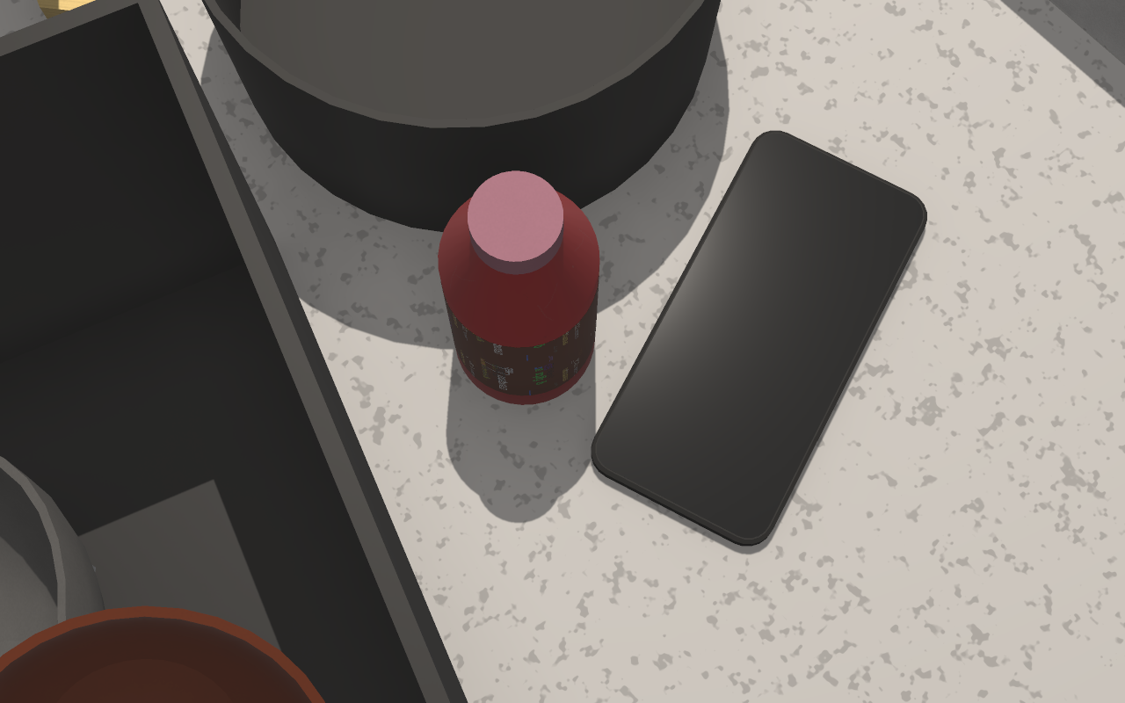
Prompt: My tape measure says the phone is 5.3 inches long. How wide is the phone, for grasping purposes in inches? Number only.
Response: 2.5

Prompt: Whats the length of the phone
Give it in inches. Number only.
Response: 5.3

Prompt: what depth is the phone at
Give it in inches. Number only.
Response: 23.4

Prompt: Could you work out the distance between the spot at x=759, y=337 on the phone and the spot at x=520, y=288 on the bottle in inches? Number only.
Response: 4.8

